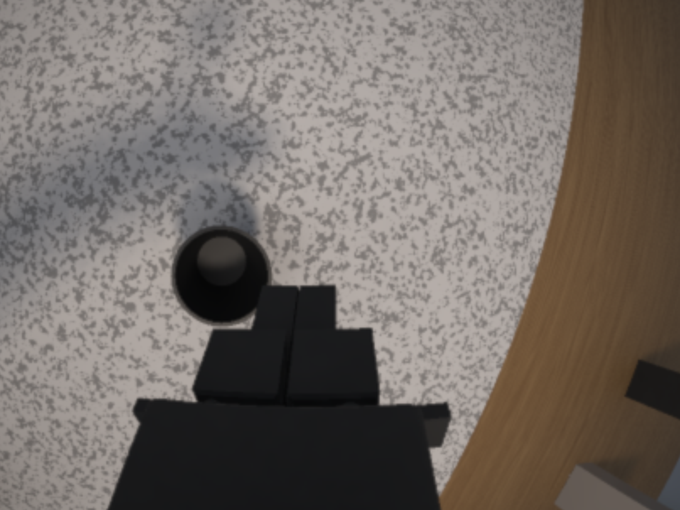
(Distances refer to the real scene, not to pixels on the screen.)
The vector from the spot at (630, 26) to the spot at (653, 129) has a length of 601 millimeters.
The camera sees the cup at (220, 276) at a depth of 355 millimeters.
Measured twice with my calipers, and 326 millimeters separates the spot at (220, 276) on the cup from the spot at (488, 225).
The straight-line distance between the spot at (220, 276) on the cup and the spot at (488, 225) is 326 millimeters.
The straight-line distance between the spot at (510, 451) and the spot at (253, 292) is 1599 millimeters.
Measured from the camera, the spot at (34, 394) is 313 millimeters away.
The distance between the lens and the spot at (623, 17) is 1420 millimeters.
